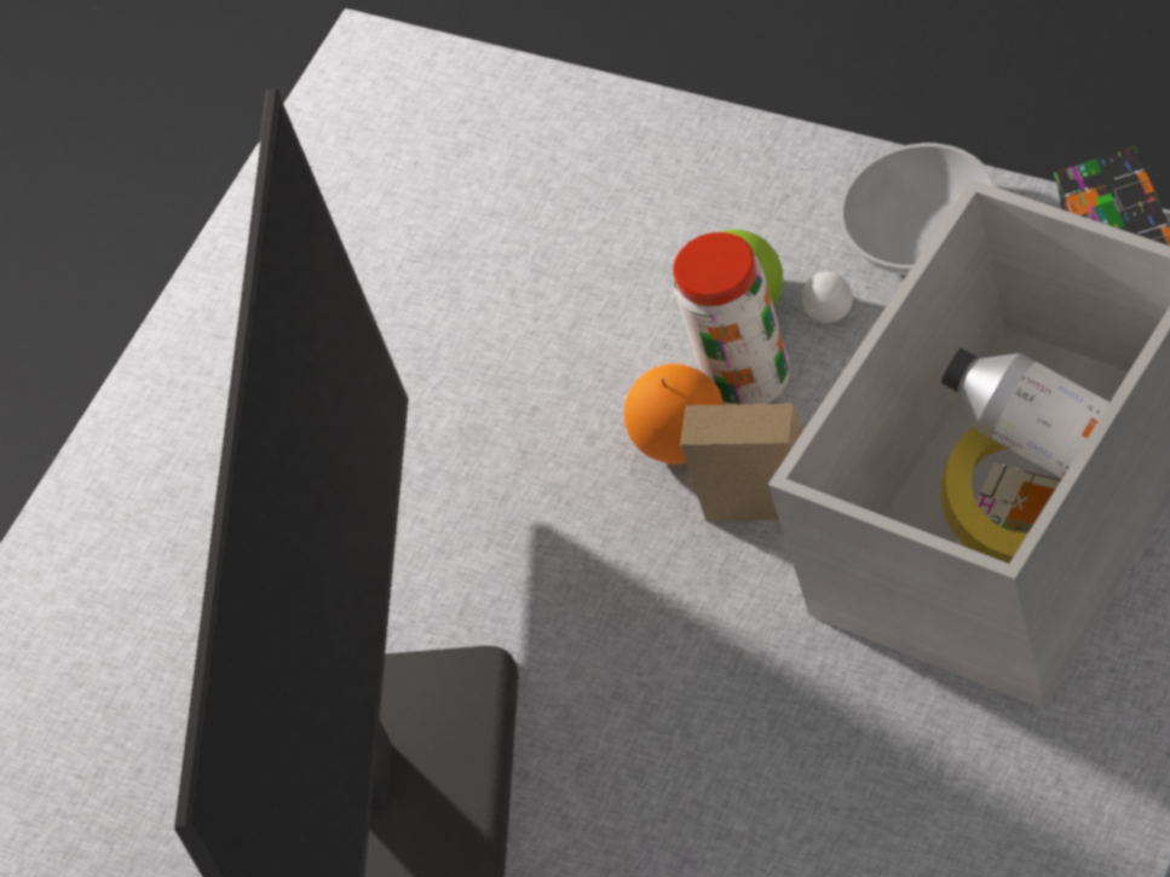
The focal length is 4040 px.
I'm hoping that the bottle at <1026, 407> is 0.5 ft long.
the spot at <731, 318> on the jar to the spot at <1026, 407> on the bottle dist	0.8 ft
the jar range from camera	9.9 ft
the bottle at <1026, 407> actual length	0.4 ft
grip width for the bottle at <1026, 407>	0.2 ft
